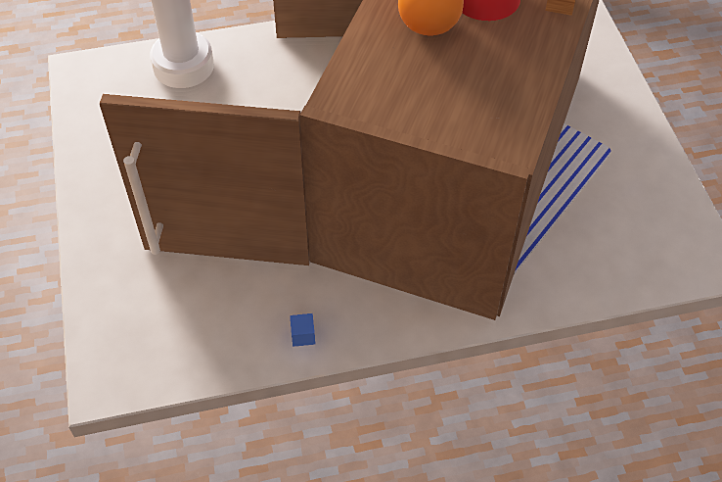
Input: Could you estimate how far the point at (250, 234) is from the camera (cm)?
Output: 114.2
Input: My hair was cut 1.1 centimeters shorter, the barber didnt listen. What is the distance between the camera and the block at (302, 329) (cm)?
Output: 110.6
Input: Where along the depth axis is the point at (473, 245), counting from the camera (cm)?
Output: 104.2
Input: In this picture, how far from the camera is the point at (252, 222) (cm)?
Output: 112.2
